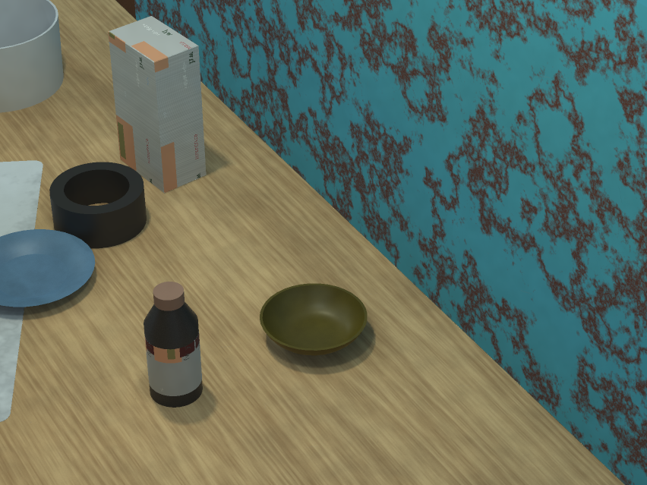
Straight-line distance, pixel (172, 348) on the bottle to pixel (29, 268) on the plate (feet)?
Somewhere around 1 ft.

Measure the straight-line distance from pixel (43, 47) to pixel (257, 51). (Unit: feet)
Looks like 1.2 ft.

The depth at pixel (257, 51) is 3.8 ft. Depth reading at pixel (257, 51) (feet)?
That's 3.8 ft.

